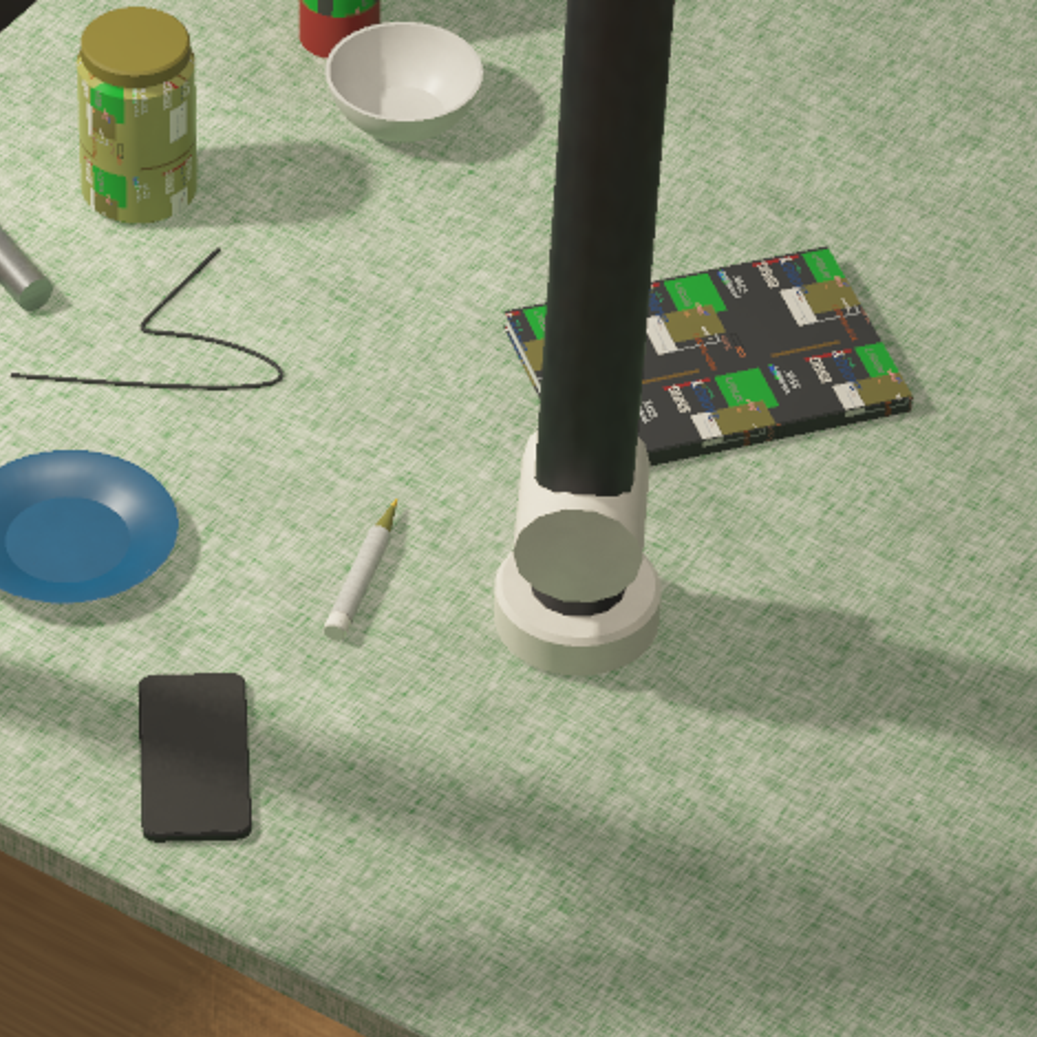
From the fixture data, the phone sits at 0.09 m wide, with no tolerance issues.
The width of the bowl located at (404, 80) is 0.14 m.
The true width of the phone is 0.09 m.
